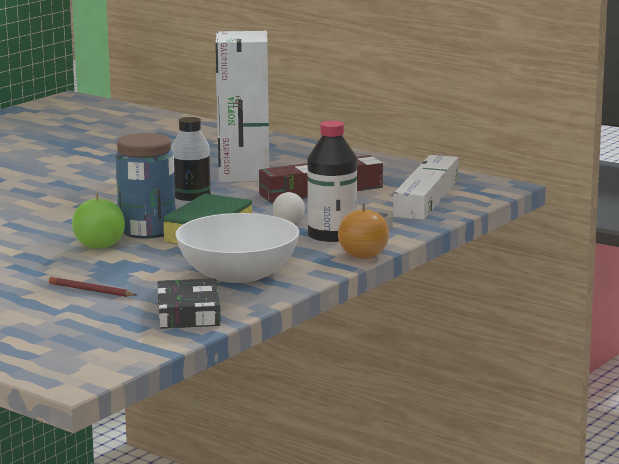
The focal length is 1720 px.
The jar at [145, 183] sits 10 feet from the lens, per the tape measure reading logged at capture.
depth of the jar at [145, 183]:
10 feet
